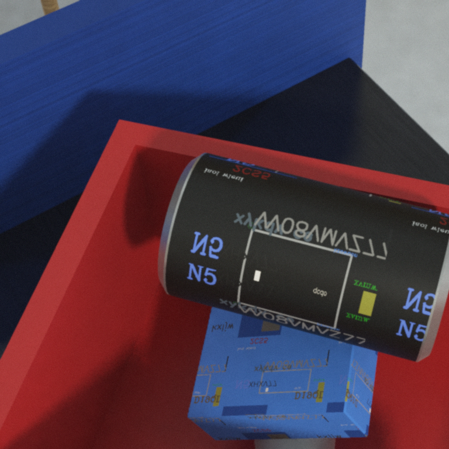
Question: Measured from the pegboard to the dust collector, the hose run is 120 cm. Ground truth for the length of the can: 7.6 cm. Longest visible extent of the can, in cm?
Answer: 7.6 cm

